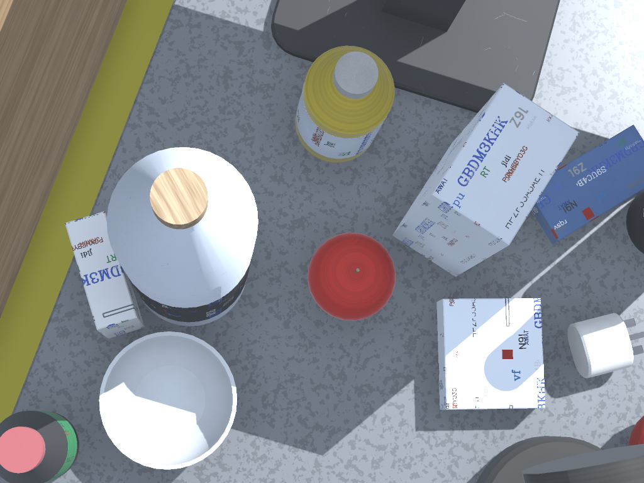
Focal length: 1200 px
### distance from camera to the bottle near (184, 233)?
64.7 centimeters

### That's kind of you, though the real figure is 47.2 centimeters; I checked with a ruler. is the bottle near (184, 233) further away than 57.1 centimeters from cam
no

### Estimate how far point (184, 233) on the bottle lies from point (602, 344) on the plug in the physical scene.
29.1 centimeters

